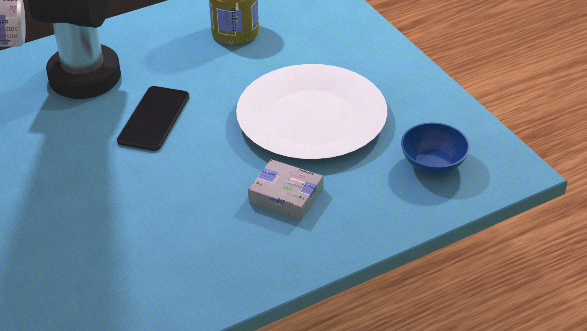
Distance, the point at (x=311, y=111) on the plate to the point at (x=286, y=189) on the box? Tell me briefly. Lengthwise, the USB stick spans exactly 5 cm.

Approximately 22 cm.

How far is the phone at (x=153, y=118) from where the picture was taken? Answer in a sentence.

It's roughly 165 cm from the lens.

